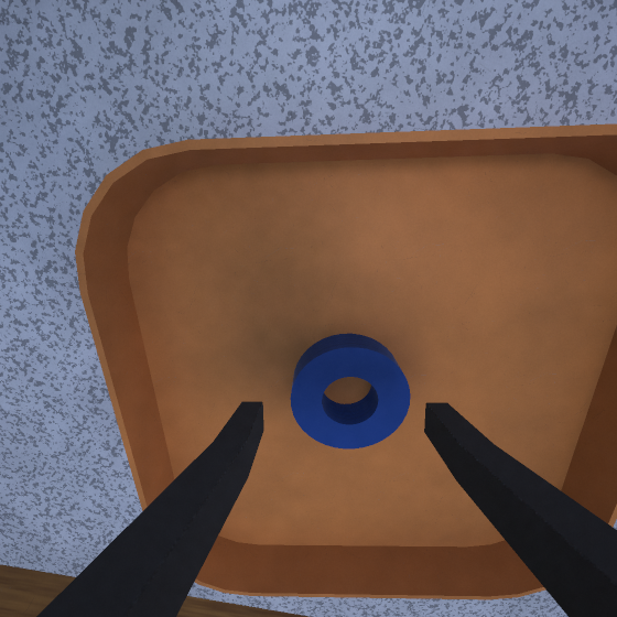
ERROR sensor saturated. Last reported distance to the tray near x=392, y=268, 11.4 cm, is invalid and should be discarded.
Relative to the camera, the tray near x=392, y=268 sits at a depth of 15.1 cm.
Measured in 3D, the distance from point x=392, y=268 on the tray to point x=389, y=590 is 22.4 cm.
